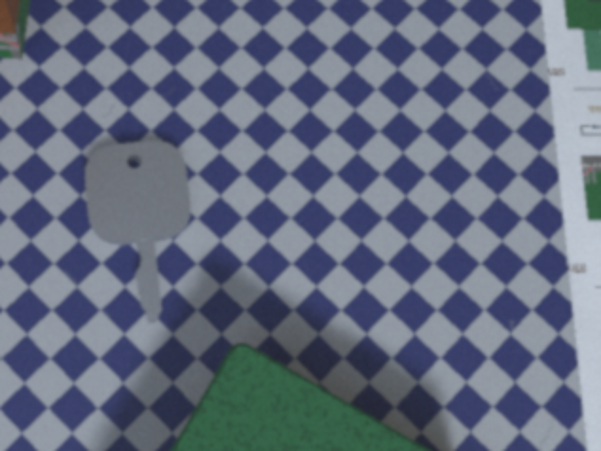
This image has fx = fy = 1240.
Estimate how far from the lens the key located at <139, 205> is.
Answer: 332 millimeters
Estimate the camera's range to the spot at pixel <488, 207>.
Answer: 345 millimeters
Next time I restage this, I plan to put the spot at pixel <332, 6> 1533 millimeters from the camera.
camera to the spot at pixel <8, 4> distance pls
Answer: 314 millimeters
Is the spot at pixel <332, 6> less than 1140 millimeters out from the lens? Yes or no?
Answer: Yes
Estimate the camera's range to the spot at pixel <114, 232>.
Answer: 329 millimeters
